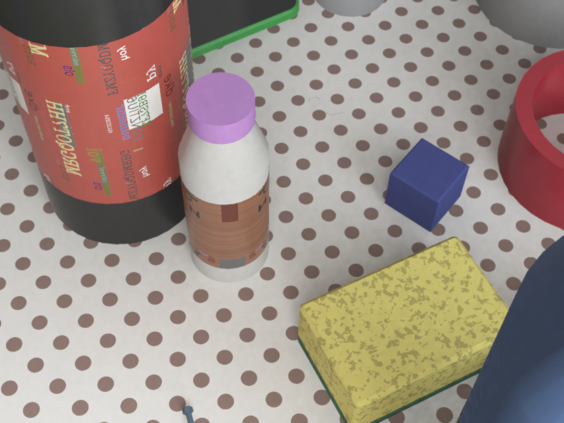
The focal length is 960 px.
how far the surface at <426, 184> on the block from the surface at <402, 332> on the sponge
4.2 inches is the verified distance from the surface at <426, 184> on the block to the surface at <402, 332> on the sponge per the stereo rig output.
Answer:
4.2 inches
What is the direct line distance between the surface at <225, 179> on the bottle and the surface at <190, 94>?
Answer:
1.9 inches
